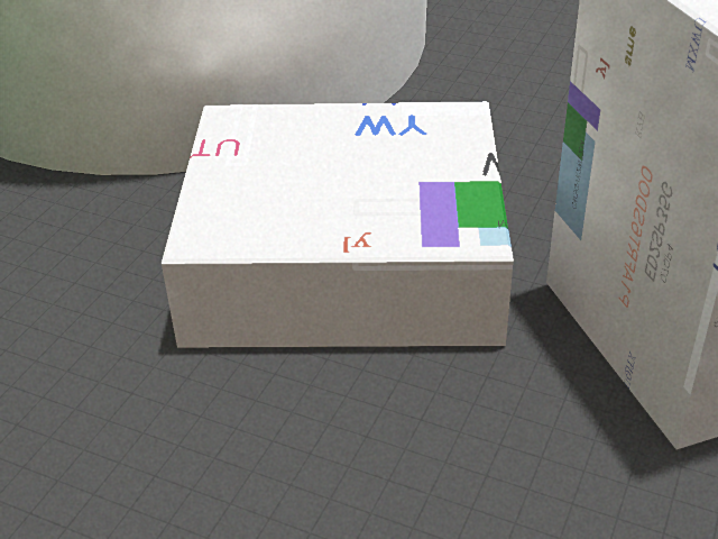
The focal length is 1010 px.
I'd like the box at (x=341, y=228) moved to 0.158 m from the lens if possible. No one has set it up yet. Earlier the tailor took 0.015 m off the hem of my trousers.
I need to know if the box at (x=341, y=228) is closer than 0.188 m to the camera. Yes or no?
No
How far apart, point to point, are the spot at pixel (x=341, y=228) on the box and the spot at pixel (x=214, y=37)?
0.084 m
